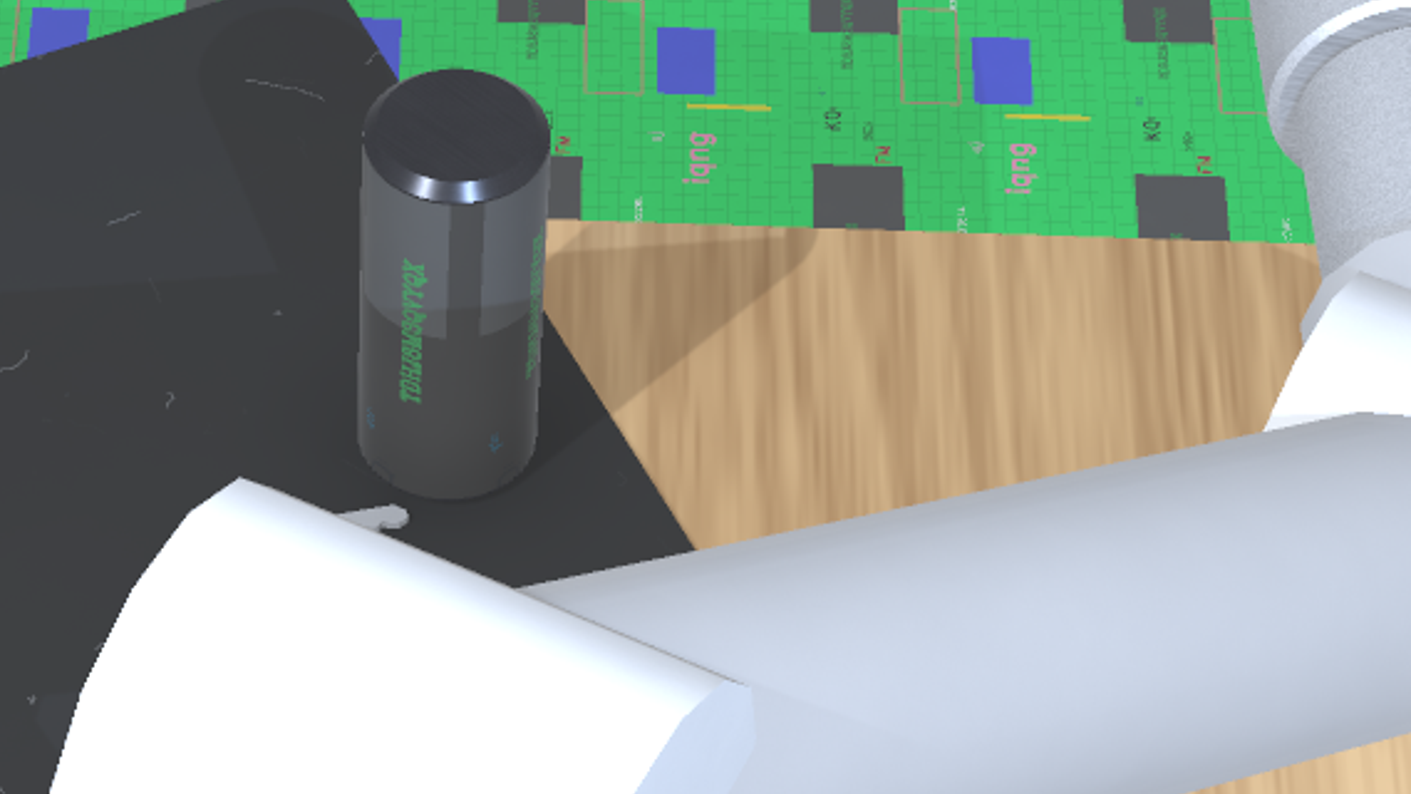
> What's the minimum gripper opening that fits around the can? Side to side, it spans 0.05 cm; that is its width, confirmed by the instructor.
About 0.05 metres, going by the photo. Is 0.05 cm a typo?
